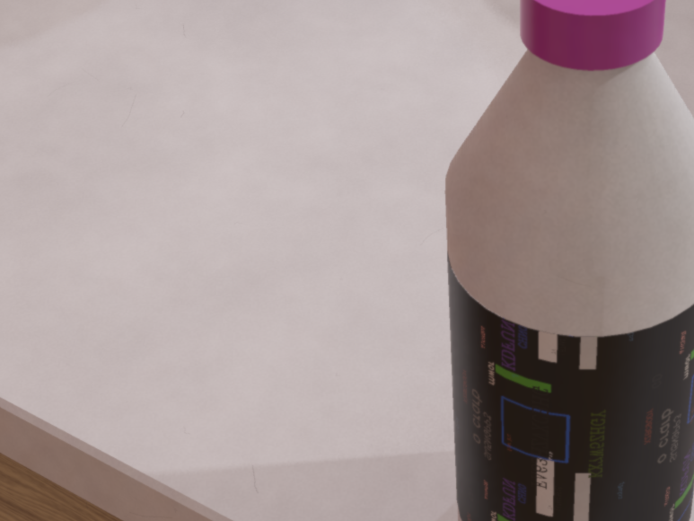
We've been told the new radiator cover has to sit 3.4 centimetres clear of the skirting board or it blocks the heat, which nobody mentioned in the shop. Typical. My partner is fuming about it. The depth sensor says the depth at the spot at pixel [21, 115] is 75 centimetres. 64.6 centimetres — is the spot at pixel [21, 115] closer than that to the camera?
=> no
